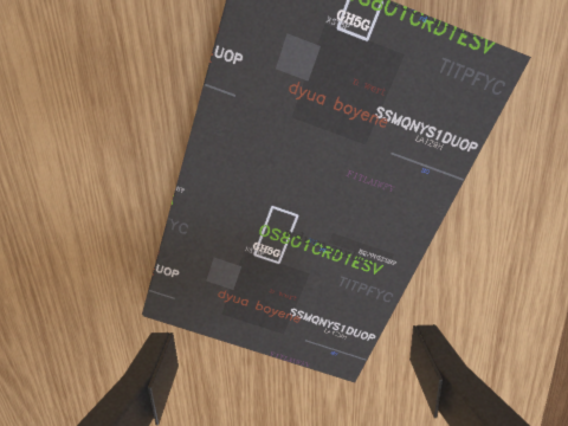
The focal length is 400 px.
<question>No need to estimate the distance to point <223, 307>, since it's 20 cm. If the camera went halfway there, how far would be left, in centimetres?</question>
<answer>10 cm.</answer>
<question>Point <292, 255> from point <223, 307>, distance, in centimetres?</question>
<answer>Roughly 4.6 cm.</answer>
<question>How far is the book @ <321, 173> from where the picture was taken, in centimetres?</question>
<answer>Roughly 17.4 cm.</answer>
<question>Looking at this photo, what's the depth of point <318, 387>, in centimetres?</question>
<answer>Roughly 23.7 cm.</answer>
